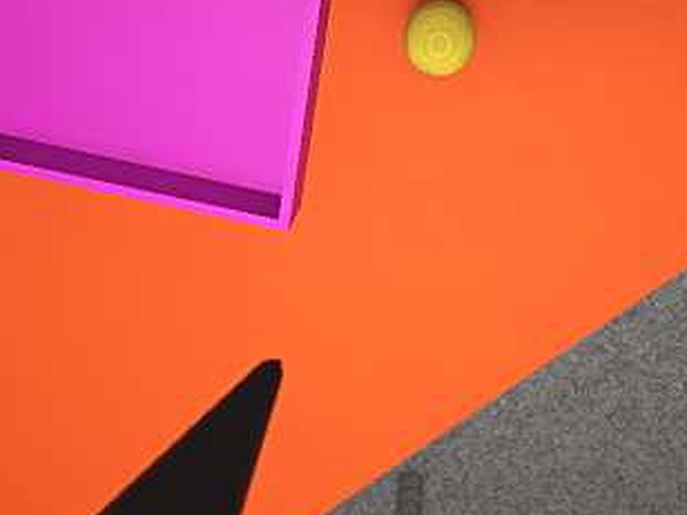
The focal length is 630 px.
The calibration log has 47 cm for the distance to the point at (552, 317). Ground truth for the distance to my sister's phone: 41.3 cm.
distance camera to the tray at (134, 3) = 40.5 cm
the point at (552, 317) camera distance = 47 cm
